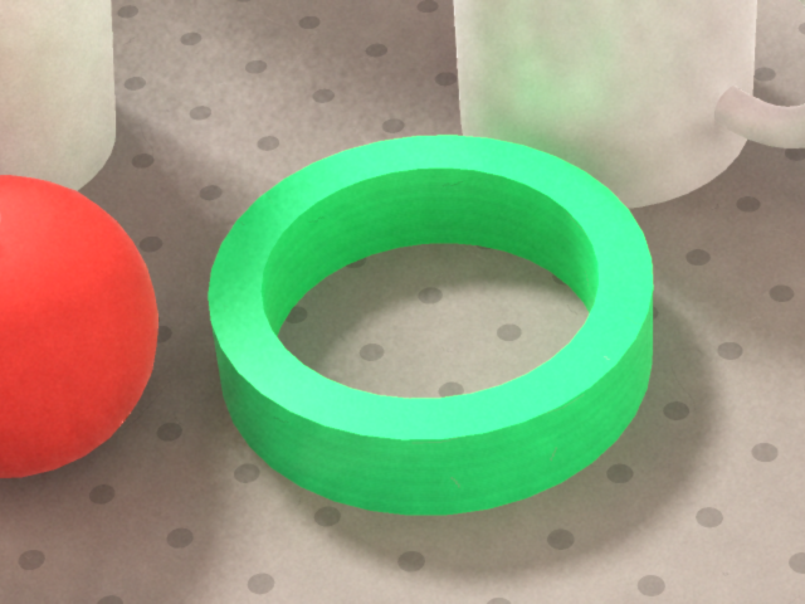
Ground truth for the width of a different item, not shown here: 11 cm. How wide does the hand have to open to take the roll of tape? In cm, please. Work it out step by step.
Distance: about 54.2 cm
Edges: (213, 333), (651, 317)
Span in the image = sqrt((651 - 213)^2 + (333 - 317)^2) = 438 px
Focal length: about 2460 px
Real span = distance * span in the image / focal length = 54.2 * 438 / 2460 = 9.7 cm
